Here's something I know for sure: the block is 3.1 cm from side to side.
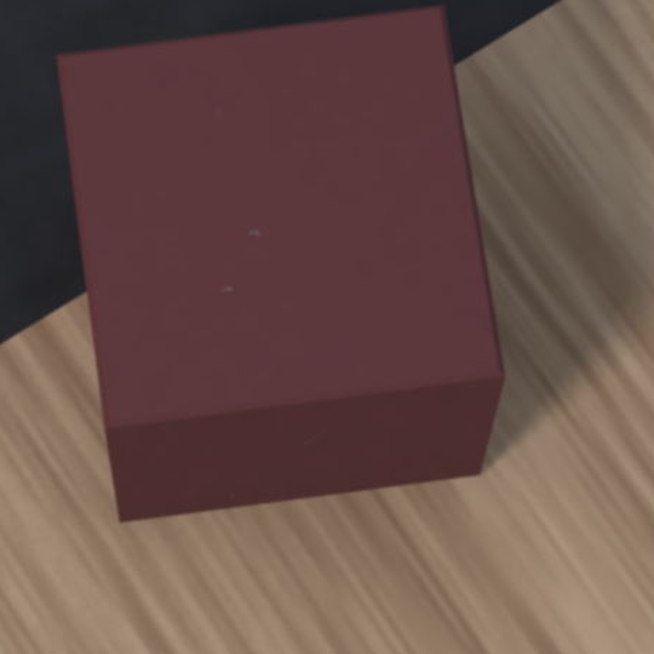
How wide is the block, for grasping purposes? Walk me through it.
Physical size = 3.1 cm (as stated)
There's nothing to calculate: the width is 3.1 cm.
